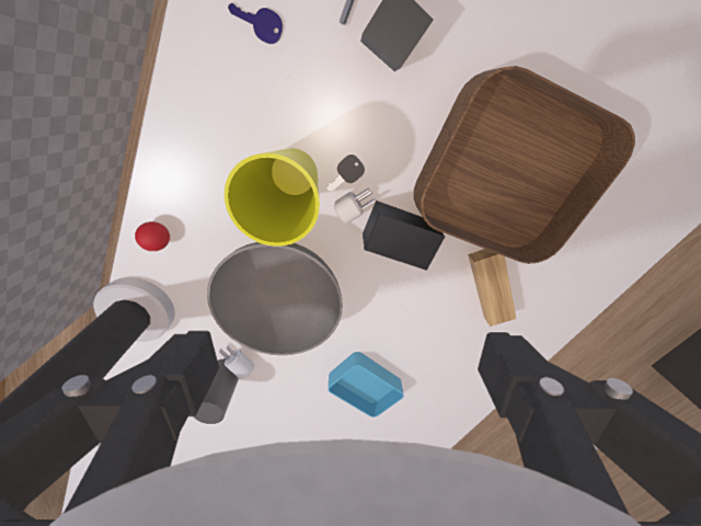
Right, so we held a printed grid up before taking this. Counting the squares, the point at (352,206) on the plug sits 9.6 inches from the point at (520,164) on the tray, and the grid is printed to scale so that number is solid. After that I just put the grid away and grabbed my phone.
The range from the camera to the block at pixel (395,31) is 12.9 inches.
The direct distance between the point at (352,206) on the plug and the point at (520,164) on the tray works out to 9.6 inches.
